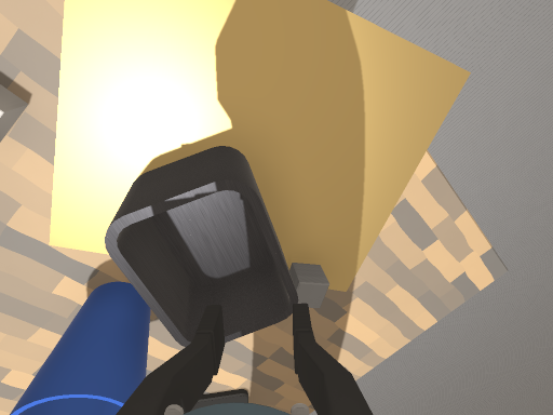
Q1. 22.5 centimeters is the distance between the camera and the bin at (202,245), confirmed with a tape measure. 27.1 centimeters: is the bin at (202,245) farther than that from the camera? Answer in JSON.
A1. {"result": false}

